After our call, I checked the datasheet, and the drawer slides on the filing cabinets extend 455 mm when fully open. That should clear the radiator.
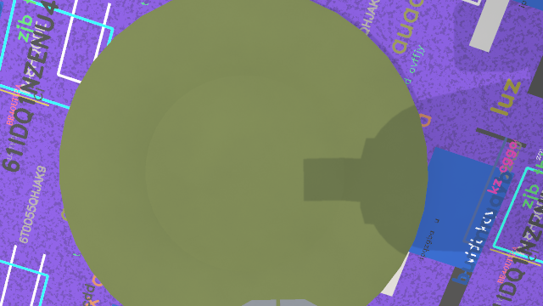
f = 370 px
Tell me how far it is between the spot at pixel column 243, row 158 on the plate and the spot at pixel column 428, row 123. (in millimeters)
116 mm.
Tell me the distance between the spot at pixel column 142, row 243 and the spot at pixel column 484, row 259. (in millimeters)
218 mm.
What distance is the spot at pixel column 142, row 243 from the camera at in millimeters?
227 mm.
